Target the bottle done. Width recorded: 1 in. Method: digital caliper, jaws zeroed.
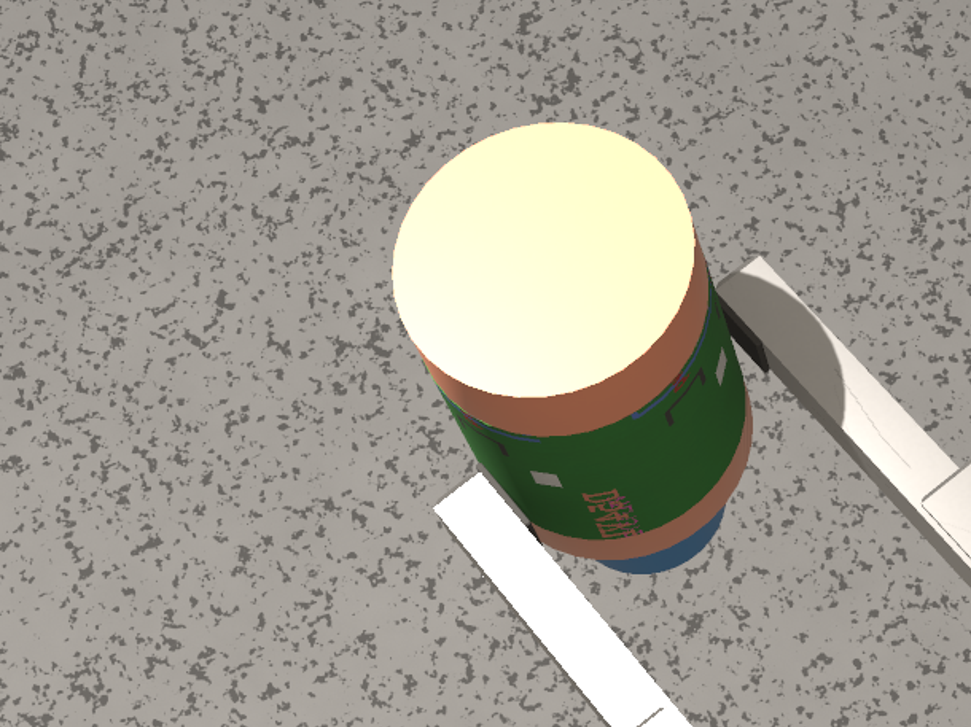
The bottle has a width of 1 in.
